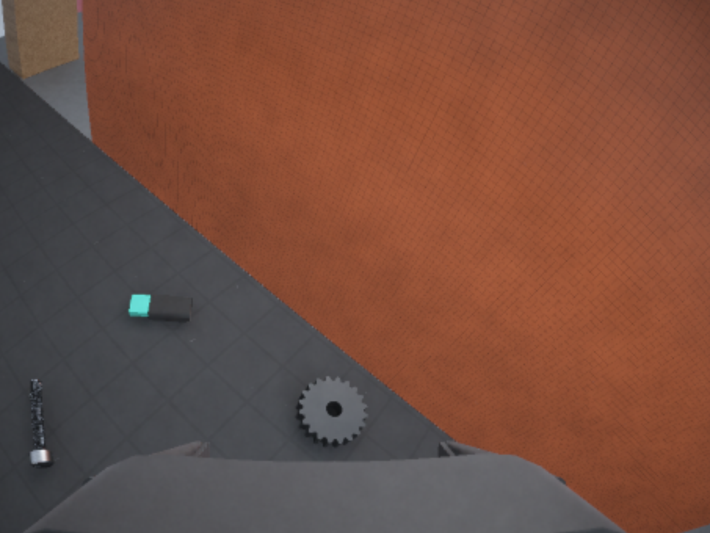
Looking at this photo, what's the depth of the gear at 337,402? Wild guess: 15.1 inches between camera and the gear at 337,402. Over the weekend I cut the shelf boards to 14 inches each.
~11.4 inches.
